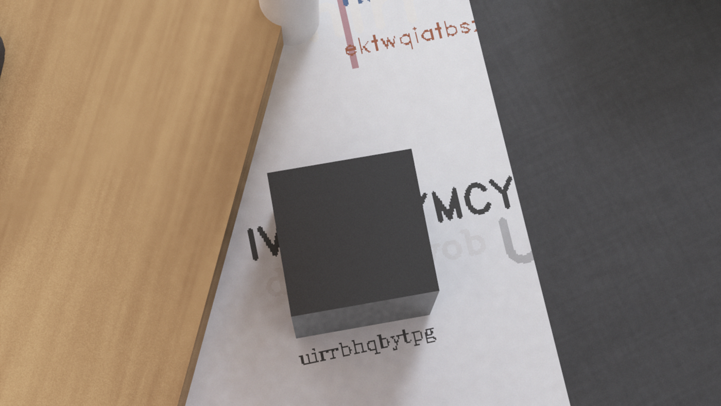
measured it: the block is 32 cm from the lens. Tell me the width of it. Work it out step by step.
Depth ≈ 32.0 cm (from the question)
Opposite edges: (280, 255), (427, 230)
Size in the image = √((427 - 280)² + (255 - 230)²) = 149 px
Focal length ≈ 1310 px
Physical size = depth × size in the image / focal length = 32.0 × 149 / 1310 = 3.6 cm
